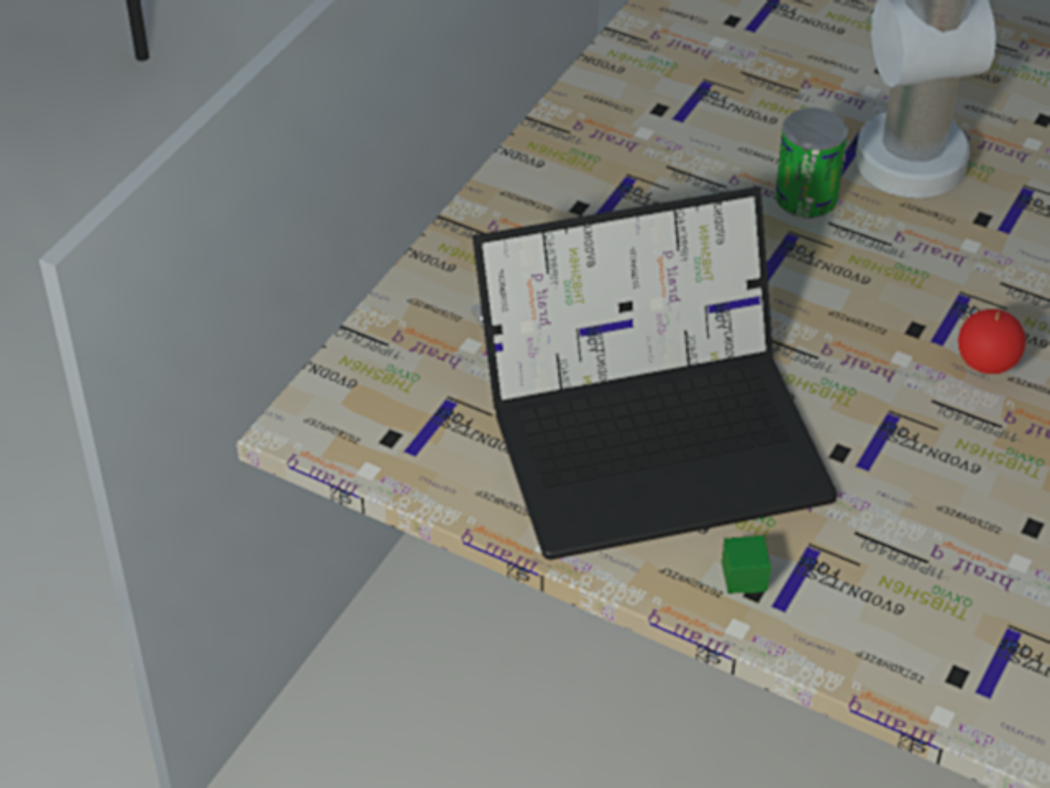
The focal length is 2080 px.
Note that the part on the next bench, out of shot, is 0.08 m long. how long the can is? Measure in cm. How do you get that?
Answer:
Depth ~ 238.6 cm
Edge pixels: (805, 217), (817, 108)
Size in the image = sqrt((817 - 805)**2 + (217 - 108)**2) = 110 px
Actual size = depth * size in the image / focal length = 238.6 * 110 / 2080 = 12.6 cm
